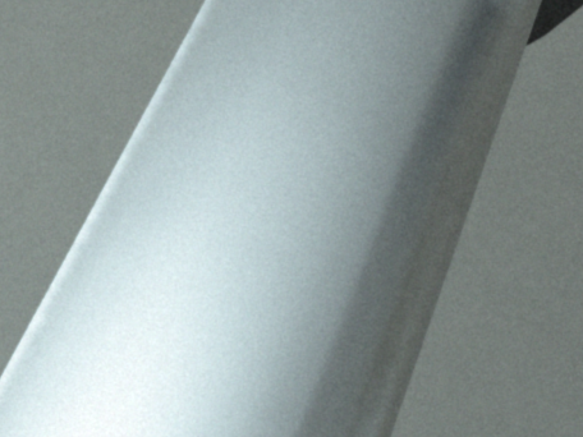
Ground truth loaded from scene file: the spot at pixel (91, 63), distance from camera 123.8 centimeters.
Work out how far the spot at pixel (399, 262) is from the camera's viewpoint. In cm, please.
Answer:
45.5 centimeters
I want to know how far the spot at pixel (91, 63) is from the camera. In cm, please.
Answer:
123.8 centimeters
